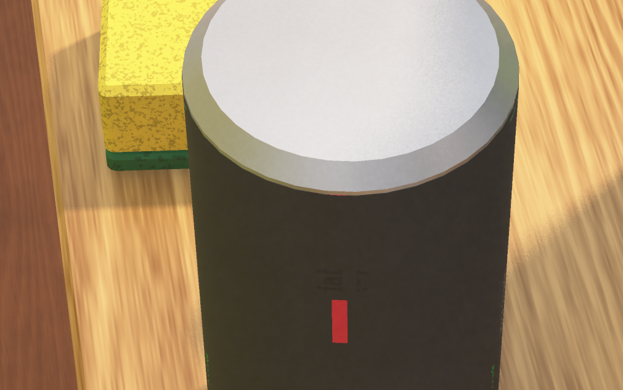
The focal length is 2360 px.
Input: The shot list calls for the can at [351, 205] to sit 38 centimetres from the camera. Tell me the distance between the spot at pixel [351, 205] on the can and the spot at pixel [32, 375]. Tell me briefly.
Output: approx 112 centimetres
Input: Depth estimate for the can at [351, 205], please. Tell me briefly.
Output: Estimated at 44 centimetres.
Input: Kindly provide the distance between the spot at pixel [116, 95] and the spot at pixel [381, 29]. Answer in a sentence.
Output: I'd say 14 centimetres.
